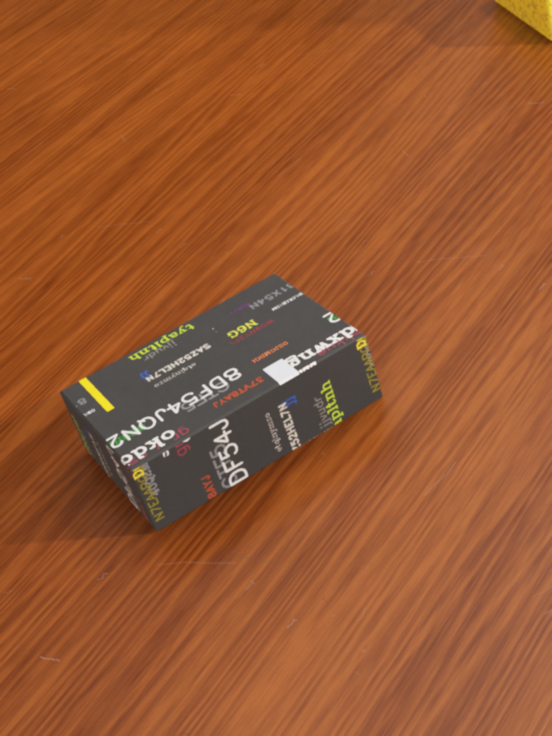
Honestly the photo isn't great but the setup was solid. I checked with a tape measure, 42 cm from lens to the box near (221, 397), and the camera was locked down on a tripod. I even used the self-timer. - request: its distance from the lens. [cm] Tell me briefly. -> The box near (221, 397) is at a depth of 42 centimetres.
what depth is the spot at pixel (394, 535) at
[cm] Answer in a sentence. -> The spot at pixel (394, 535) is at a depth of 38.7 centimetres.
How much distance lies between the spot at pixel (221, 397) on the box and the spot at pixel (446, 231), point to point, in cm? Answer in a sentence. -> The Euclidean distance from the spot at pixel (221, 397) on the box to the spot at pixel (446, 231) measures 13.9 centimetres.
